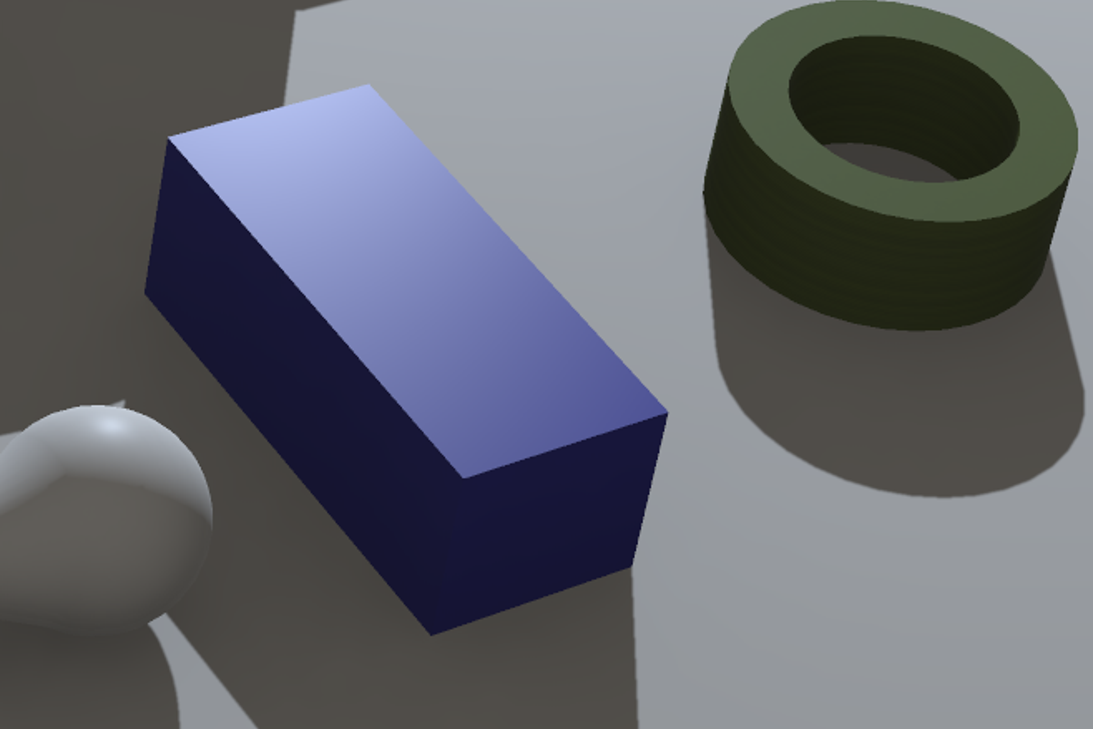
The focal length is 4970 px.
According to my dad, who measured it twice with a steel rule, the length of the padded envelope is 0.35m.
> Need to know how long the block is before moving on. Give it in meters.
0.075
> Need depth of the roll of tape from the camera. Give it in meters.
0.653
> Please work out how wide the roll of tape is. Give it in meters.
0.048
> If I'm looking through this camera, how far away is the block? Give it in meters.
0.598
